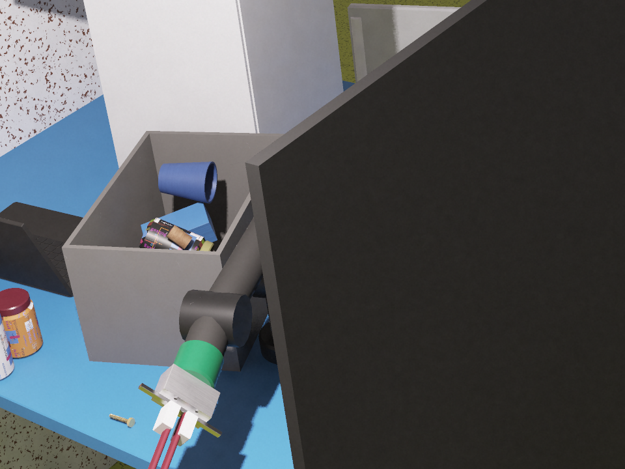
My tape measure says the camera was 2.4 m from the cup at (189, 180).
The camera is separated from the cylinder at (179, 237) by 2.3 m.
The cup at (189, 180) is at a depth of 2.4 m.
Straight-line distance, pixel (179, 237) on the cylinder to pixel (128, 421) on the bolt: 0.3 m.
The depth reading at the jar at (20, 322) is 2.3 m.
